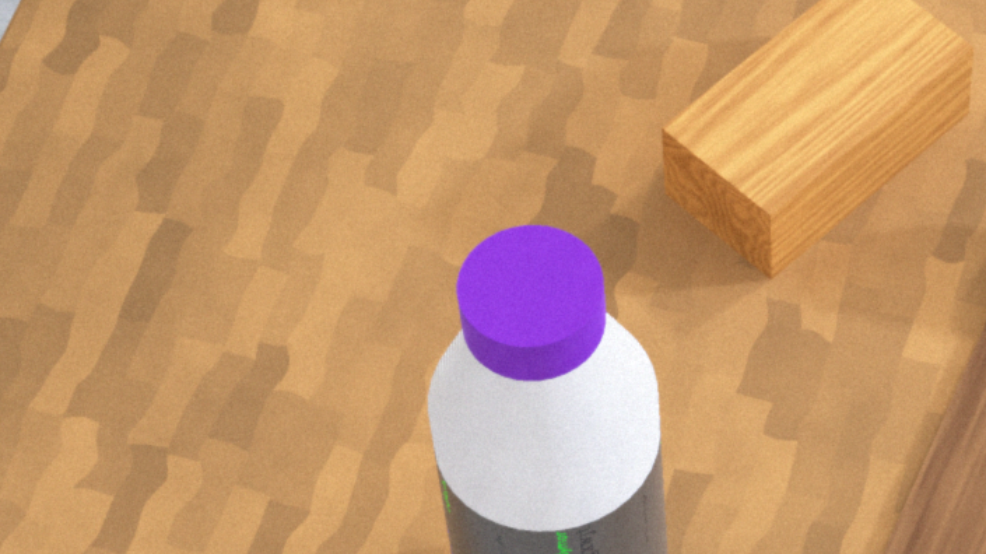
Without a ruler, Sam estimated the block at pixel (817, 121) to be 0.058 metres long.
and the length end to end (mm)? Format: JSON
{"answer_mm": 80}

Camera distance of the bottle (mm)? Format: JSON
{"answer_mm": 721}

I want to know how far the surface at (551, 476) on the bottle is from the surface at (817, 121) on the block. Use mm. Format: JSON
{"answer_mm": 177}

